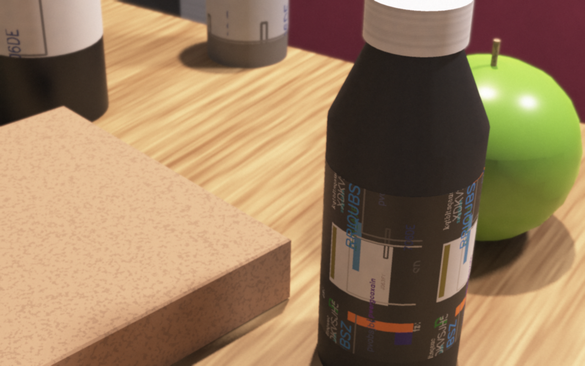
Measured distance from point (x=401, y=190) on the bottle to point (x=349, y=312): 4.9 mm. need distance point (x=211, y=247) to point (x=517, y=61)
14.3 cm
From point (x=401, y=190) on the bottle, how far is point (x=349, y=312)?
About 4.9 cm, going by the photo. Is 4.9 mm a typo?
